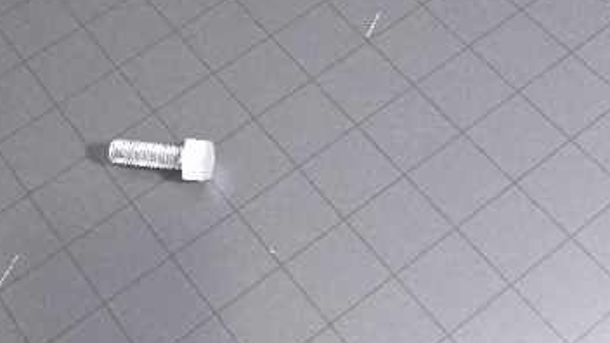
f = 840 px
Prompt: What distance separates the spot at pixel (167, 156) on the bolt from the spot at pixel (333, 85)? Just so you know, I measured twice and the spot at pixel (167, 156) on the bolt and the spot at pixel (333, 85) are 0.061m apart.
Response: 0.061m

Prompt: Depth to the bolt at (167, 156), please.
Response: 0.268m

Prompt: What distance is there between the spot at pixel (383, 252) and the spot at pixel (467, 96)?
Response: 0.063m

